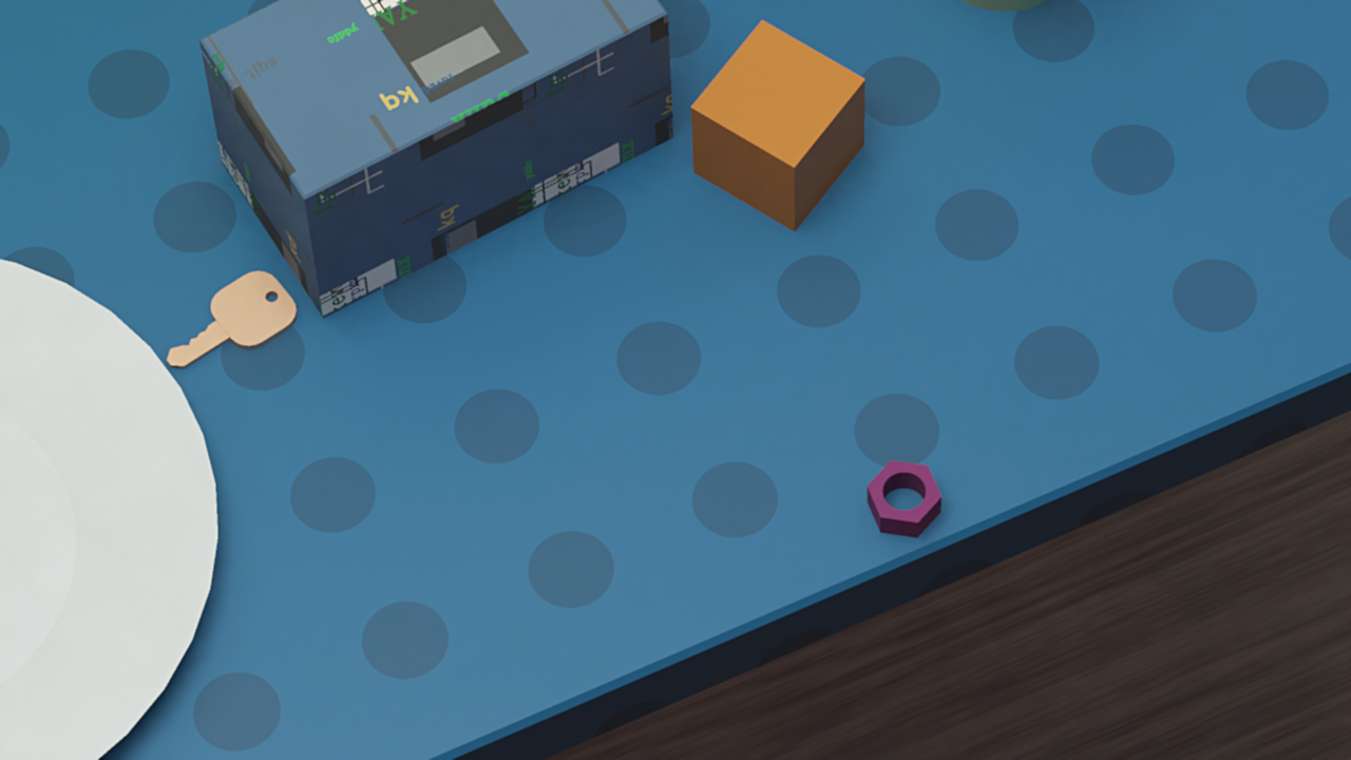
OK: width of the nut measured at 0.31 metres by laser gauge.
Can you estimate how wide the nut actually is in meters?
I think there's been a mix-up: it looks like 0.02 metres, not 0.31 metres.
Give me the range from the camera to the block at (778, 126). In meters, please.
1.63 metres
